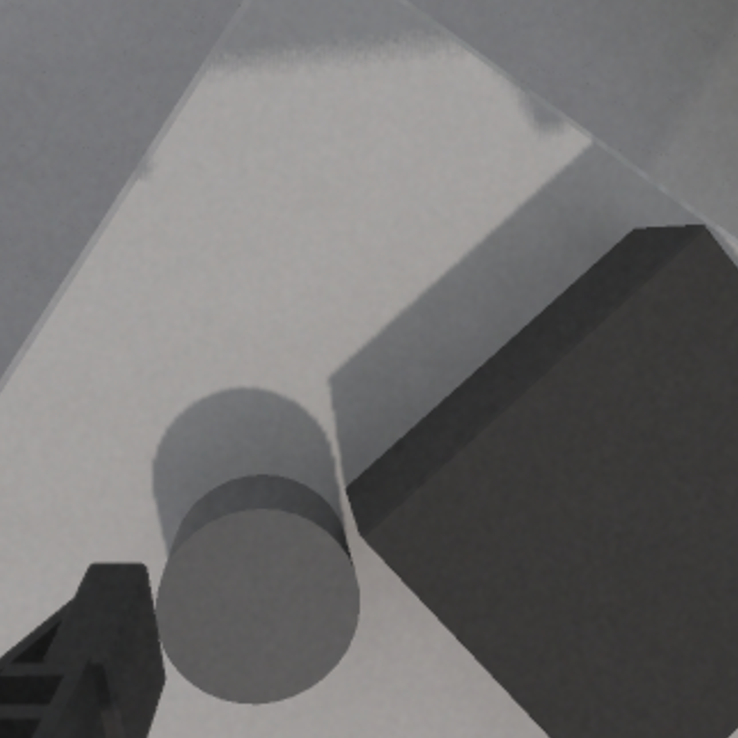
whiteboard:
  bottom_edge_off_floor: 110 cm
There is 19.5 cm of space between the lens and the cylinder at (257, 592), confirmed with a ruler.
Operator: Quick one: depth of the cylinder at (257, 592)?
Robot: 19.5 cm
